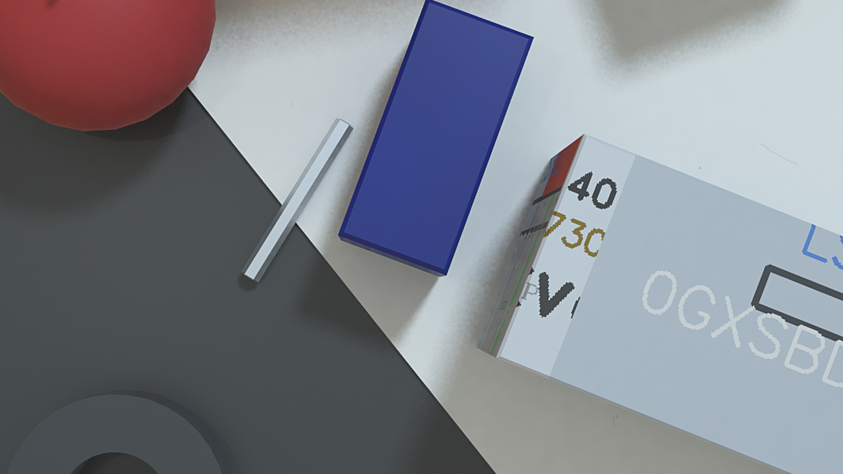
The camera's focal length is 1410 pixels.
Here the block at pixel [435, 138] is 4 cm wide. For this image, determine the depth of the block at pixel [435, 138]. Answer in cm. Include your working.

Physical span = 4.0 cm (given)
Opposite edges: (381, 118), (489, 158)
Apparent span = sqrt((489 - 381)**2 + (158 - 118)**2) = 115 px
Distance = focal length * physical span / apparent span = 1410 * 4.0 / 115 = 49.0 cm
